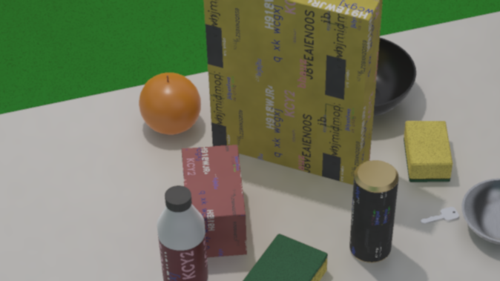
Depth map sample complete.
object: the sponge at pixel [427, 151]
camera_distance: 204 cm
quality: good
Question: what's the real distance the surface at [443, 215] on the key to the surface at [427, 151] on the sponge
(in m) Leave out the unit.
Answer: 0.12

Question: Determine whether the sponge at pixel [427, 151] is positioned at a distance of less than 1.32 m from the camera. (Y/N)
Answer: N

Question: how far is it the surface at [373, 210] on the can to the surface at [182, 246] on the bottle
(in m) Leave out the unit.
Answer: 0.3

